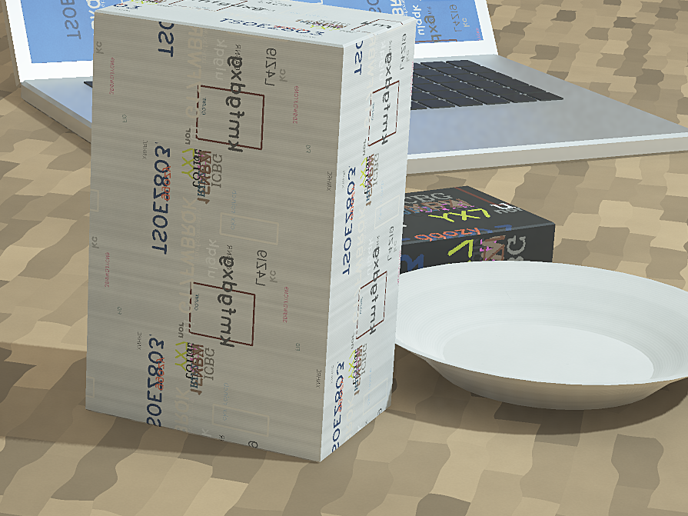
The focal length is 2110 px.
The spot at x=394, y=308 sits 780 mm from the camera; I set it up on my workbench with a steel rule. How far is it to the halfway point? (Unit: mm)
390 mm

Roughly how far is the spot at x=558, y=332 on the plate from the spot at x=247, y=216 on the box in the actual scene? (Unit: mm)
199 mm

